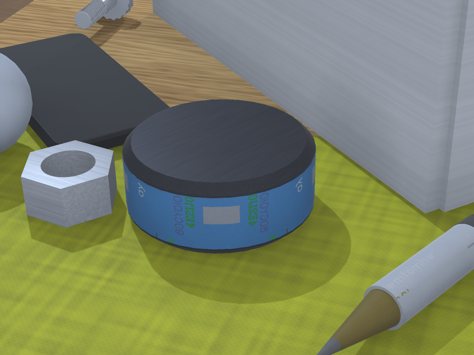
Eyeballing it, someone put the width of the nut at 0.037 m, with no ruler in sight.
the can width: 0.082 m
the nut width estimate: 0.042 m
